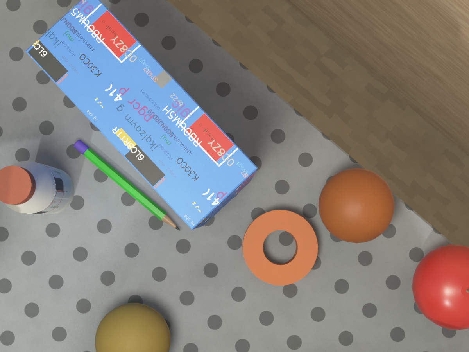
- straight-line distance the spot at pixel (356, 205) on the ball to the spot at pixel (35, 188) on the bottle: 10.5 inches.
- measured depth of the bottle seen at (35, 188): 23.4 inches.
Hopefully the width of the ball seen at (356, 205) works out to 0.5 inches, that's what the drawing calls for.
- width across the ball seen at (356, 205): 2.6 inches.
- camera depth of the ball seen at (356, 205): 25.1 inches.
